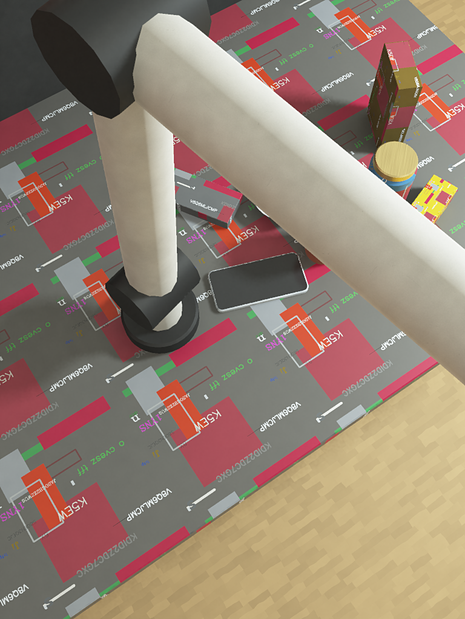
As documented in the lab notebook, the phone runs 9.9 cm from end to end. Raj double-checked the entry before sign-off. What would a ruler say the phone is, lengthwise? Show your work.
True span ~ 9.9 cm (as stated)
Answer: 9.9 cm
